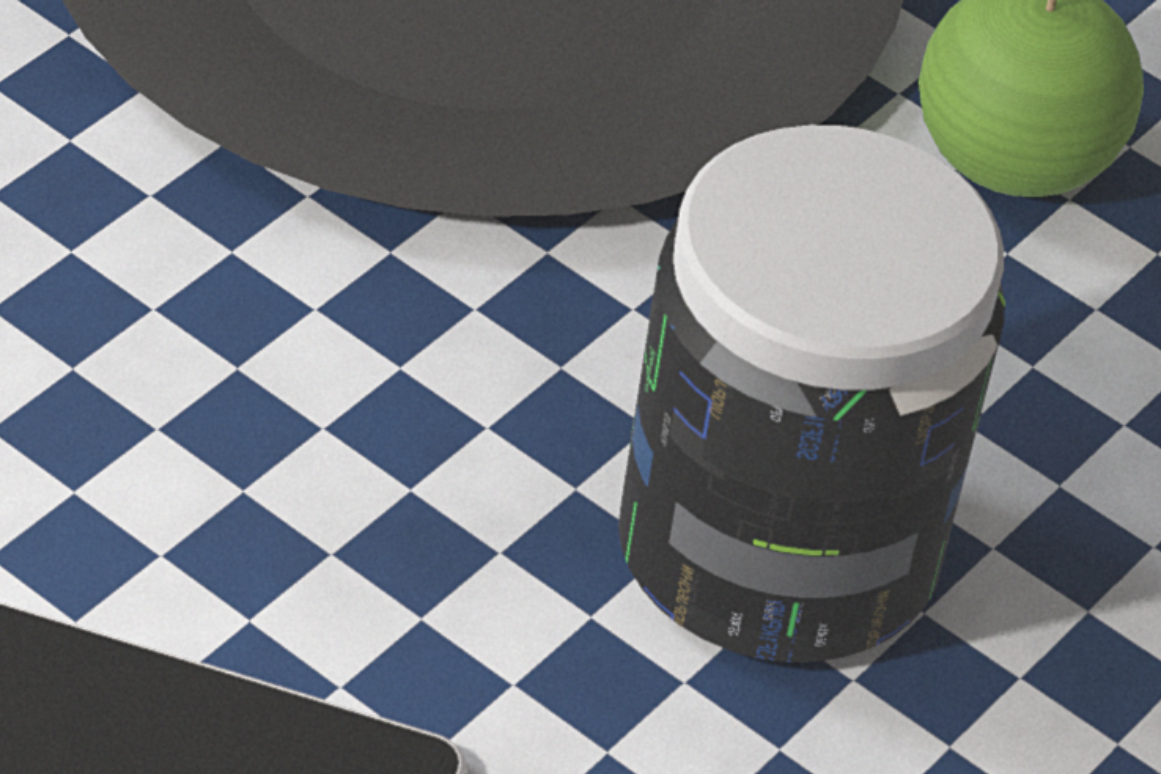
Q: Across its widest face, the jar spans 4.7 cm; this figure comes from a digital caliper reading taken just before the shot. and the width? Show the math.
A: Real size = 4.7 cm, as given
So the width is 4.7 cm.
